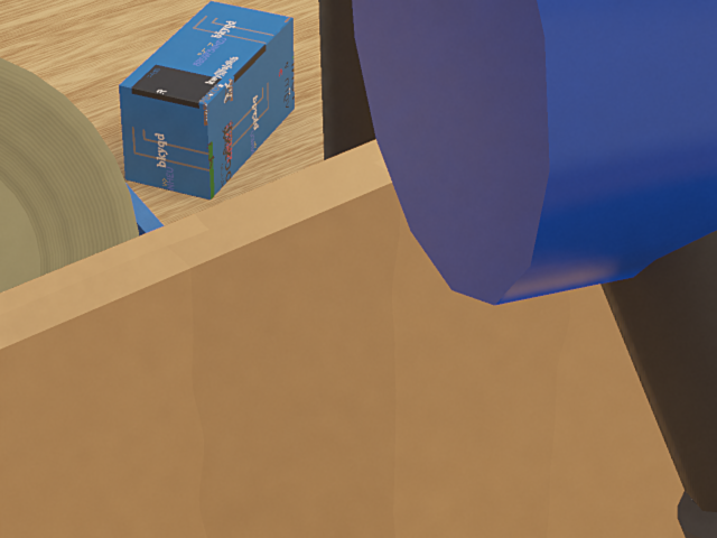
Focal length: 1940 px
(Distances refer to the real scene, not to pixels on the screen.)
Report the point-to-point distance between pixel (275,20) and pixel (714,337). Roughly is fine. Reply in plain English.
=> approx 110 cm
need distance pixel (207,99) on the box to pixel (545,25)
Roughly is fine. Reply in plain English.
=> 103 cm or so.
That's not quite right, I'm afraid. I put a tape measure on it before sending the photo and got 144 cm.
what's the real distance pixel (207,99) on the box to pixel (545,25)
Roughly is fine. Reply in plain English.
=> It comes to 144 cm.
